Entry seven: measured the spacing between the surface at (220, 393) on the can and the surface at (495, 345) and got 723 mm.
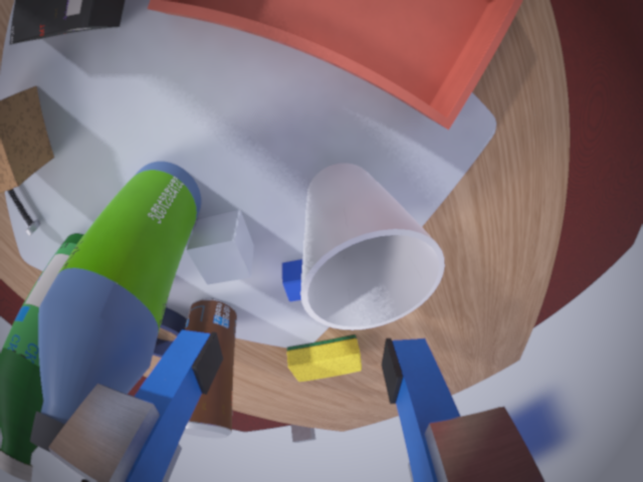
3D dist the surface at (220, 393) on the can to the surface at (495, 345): 723 mm.
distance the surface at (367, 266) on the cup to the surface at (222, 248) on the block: 119 mm.
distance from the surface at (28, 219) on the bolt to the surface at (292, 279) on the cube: 335 mm.
